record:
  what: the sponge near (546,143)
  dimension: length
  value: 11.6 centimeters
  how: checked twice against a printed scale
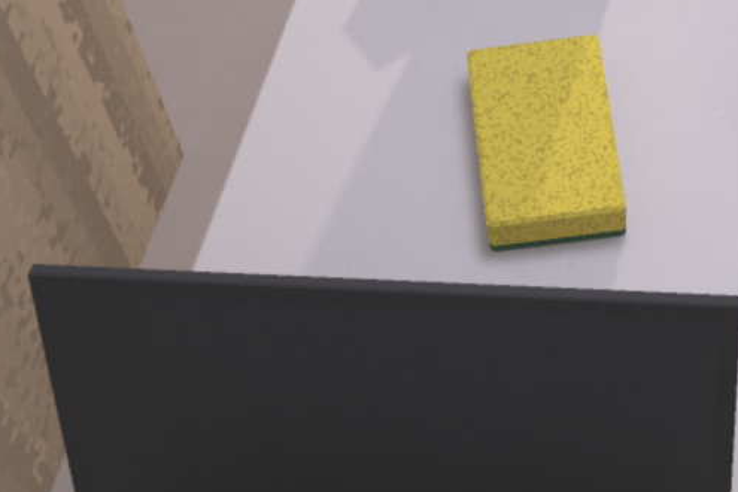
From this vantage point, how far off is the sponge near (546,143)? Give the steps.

Real span ≈ 11.6 cm (as stated)
Opposite edges: (534, 41), (559, 243)
Span in the image = √((559 - 534)² + (243 - 41)²) = 204 px
Focal length ≈ 1900 px
Depth = focal length × real span / span in the image = 1900 × 11.6 / 204 = 108.0 cm
